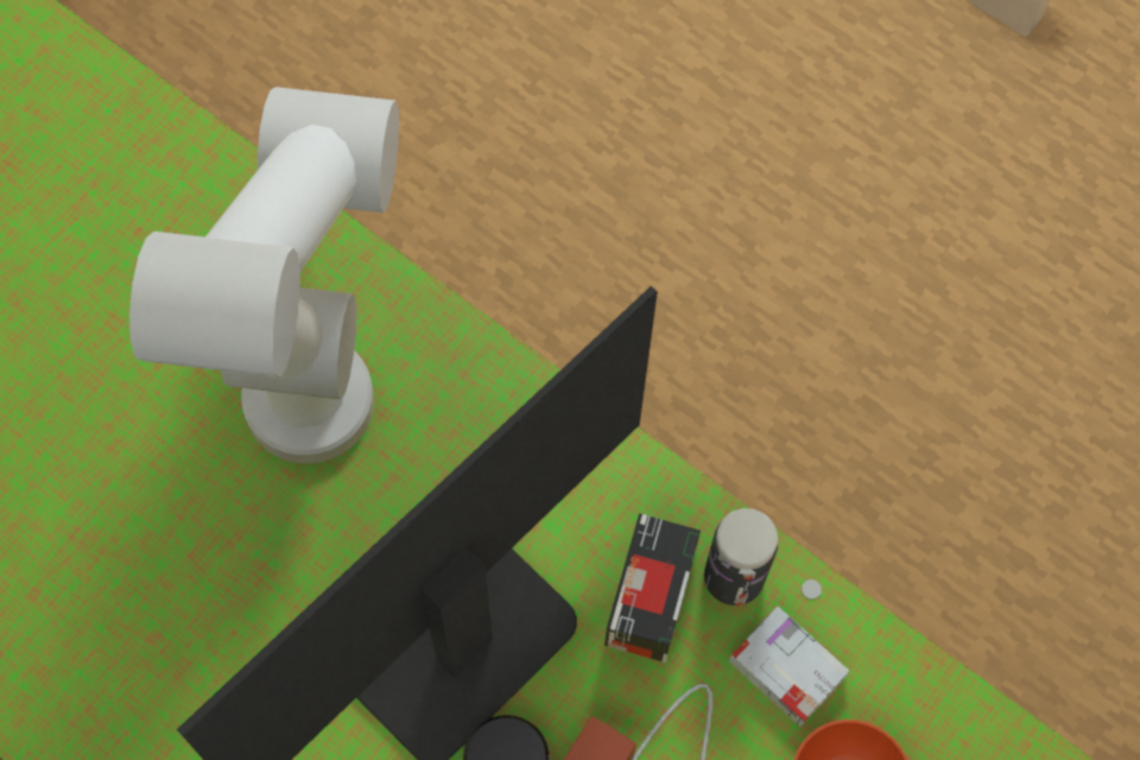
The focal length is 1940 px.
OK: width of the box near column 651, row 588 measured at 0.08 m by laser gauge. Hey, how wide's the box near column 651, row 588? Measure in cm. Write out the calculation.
Real size = 8.0 cm (given)
So the width is 8.0 cm.
